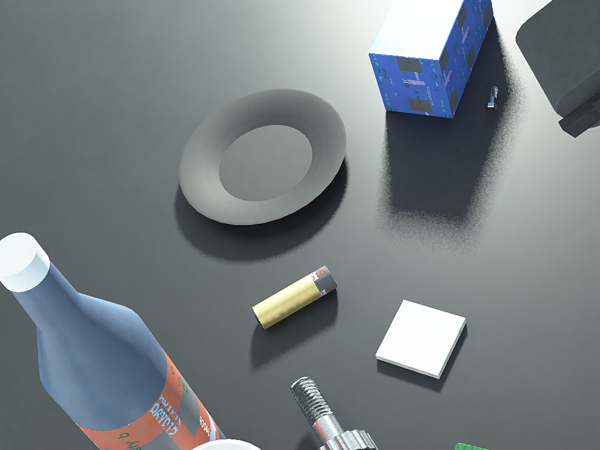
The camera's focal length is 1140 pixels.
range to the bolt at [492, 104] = 1011 millimeters
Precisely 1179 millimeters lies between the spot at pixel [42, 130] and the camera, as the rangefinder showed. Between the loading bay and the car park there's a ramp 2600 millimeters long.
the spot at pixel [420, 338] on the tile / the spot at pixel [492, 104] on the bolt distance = 245 millimeters
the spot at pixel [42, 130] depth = 1179 millimeters
